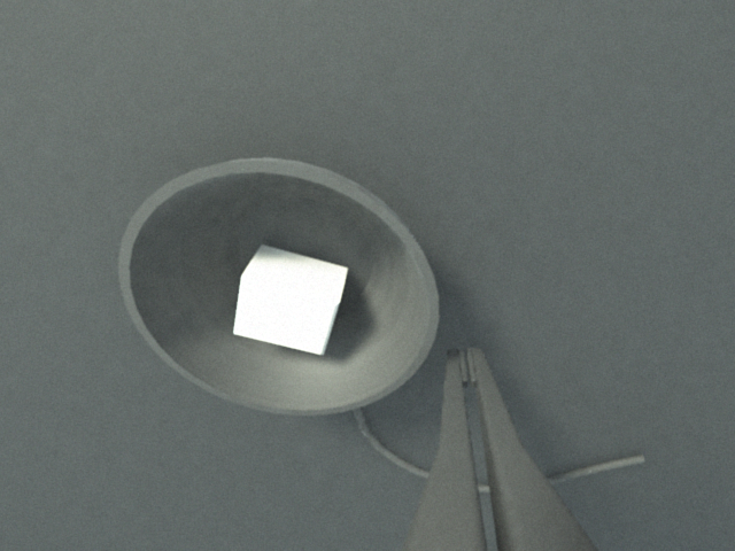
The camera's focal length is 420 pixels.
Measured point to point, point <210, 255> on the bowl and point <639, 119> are 15 cm apart.
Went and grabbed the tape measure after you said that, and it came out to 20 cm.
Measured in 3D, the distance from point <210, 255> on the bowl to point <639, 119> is 20 cm.
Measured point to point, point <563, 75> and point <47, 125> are 21.7 cm apart.
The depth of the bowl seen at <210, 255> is 20.8 cm.
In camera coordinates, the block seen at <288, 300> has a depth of 18.7 cm.
